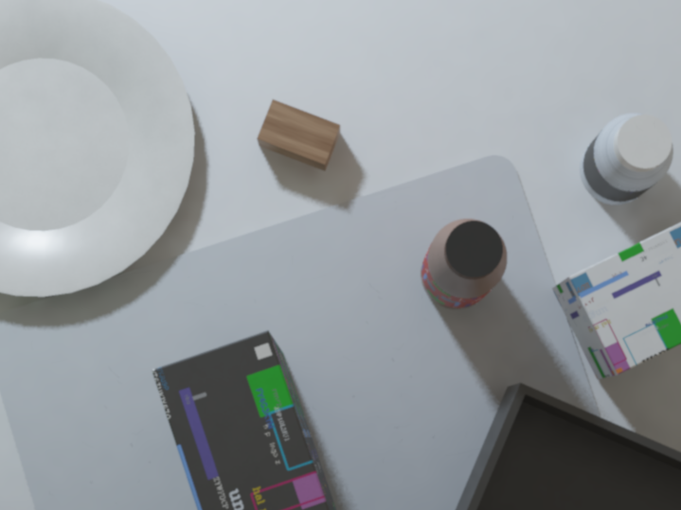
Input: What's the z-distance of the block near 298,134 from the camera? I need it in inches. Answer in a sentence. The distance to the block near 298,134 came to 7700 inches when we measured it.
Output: It looks closer to 39.7 inches, so I'd double-check that 7700 inches.
